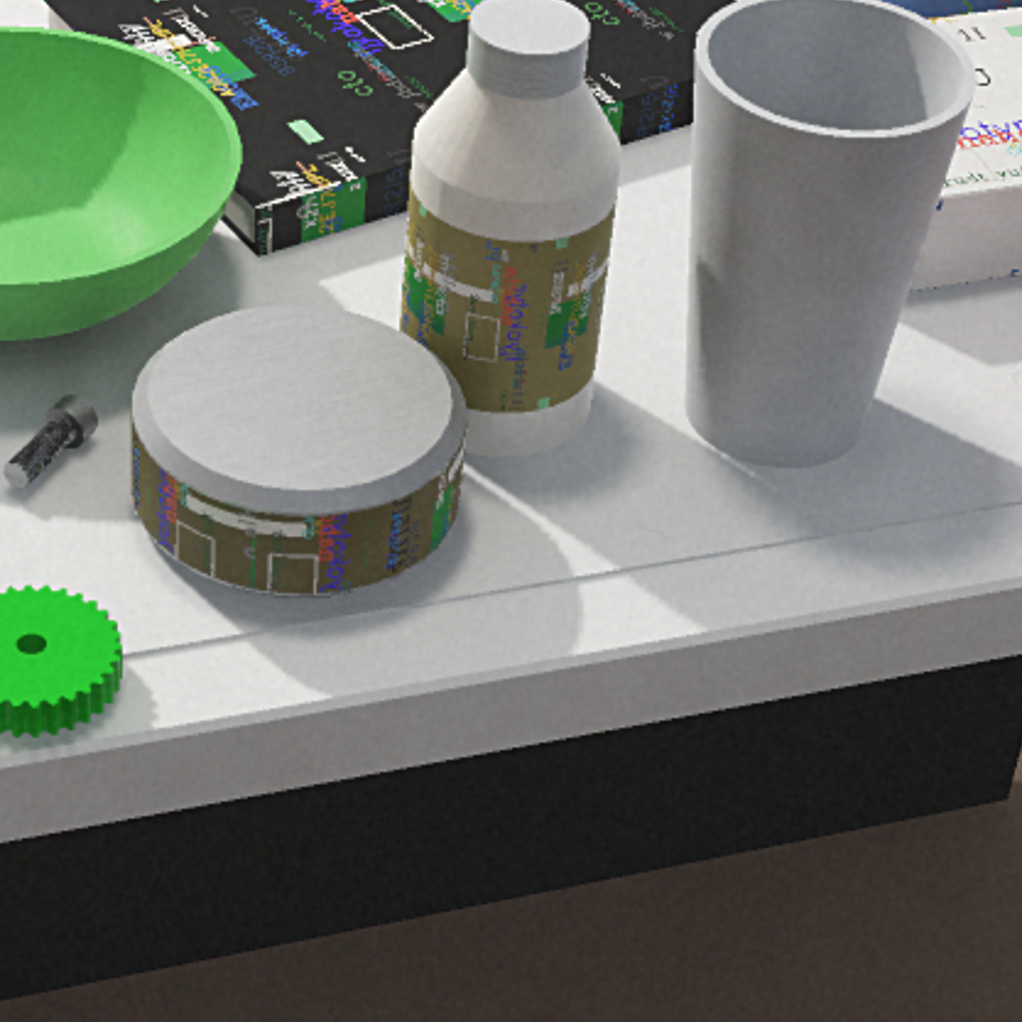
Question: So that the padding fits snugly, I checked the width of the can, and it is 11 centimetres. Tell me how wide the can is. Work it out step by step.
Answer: Physical size ≈ 11.0 cm (given)
No estimate is needed, so the answer is 11.0 cm.
